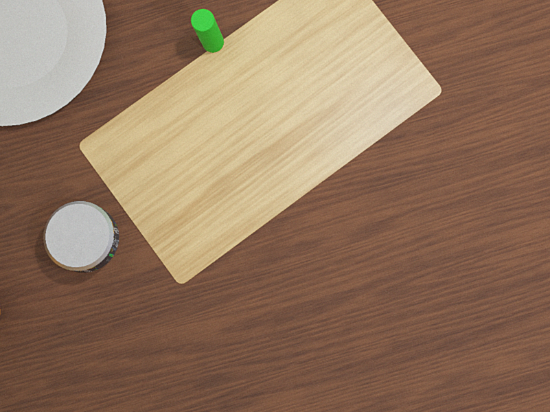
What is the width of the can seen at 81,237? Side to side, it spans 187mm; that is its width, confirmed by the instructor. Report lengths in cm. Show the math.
Physical span = 18.7 cm (as stated)
So the width is 18.7 cm.
